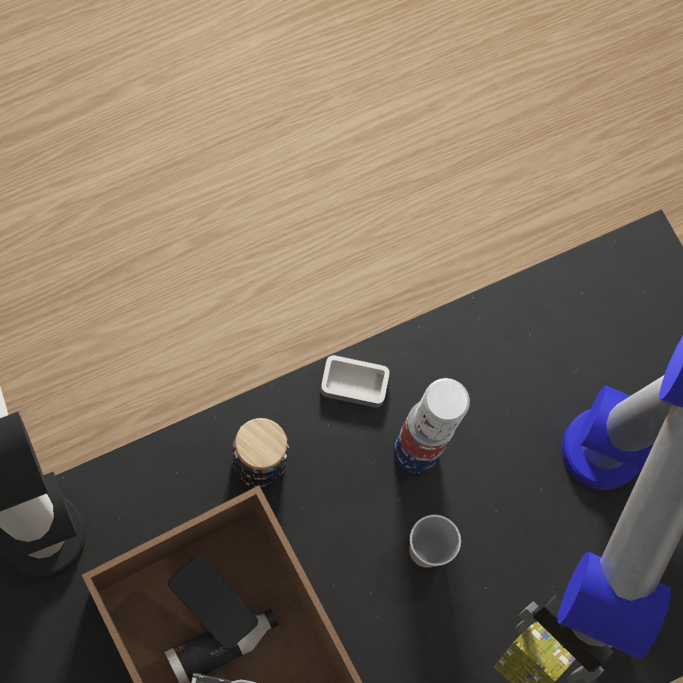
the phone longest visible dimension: 0.14 m.
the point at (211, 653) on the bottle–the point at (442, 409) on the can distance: 0.54 m.
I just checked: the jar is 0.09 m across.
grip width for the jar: 0.09 m.
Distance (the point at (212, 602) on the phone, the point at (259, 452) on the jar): 0.26 m.
